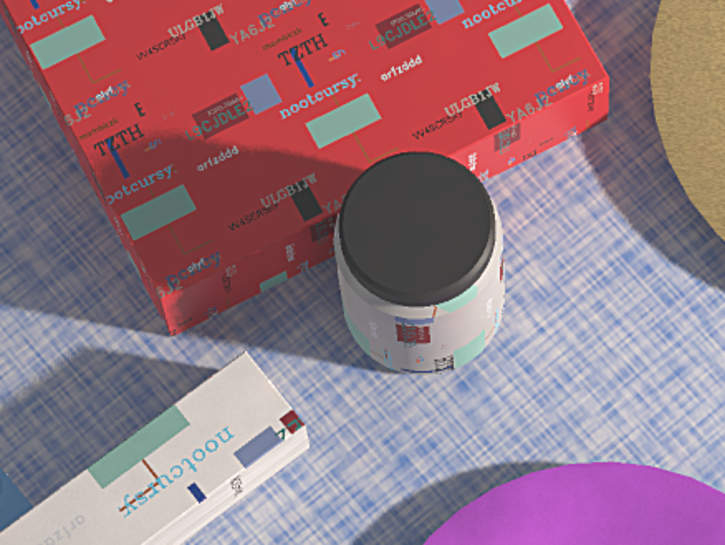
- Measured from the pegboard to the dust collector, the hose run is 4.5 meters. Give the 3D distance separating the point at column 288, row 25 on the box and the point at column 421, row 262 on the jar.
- 0.16 meters
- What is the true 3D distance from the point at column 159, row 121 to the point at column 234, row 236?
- 0.06 meters
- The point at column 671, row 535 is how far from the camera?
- 1.78 meters
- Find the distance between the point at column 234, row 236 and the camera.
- 1.79 meters
